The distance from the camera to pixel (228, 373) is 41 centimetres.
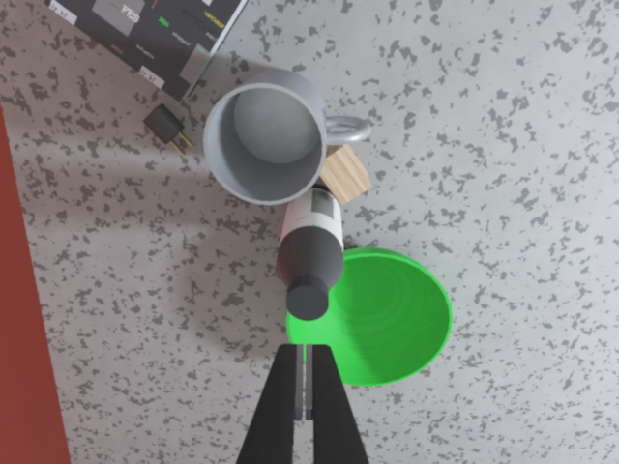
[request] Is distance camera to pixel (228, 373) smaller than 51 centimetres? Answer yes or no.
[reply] yes
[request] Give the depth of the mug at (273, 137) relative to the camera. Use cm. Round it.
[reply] 30
